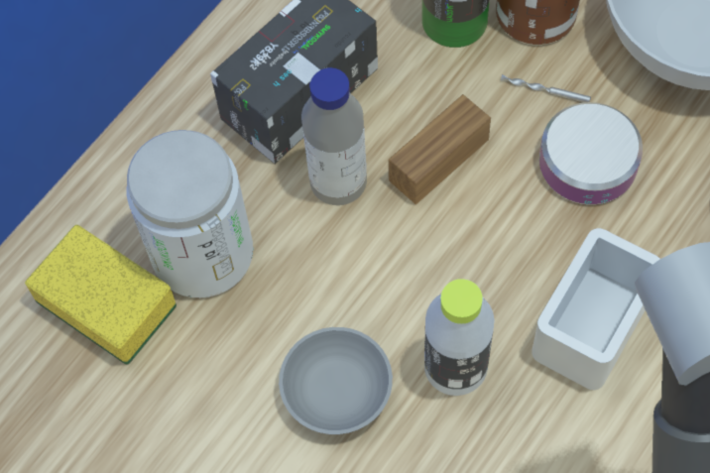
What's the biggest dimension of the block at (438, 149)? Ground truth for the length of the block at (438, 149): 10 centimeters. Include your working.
True span = 10.0 cm (given)
Answer: 10.0 cm
